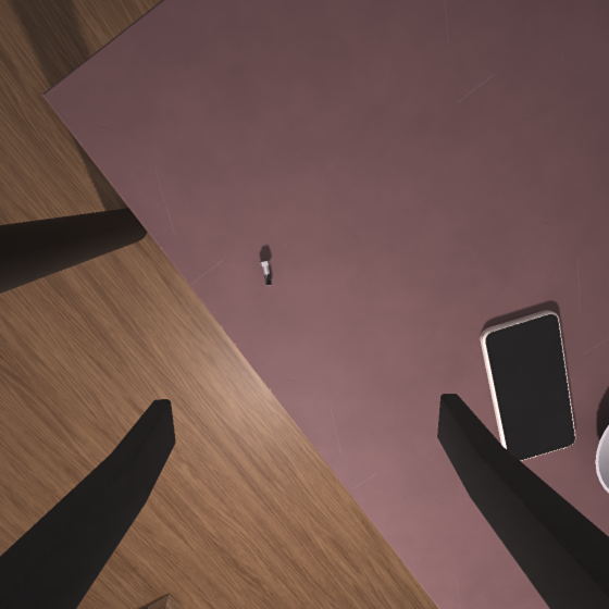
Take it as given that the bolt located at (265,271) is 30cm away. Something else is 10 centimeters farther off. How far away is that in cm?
40 centimeters
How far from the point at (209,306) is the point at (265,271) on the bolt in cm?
5.2 centimeters
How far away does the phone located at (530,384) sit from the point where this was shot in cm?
33.6 centimeters
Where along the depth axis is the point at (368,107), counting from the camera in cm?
27.9 centimeters
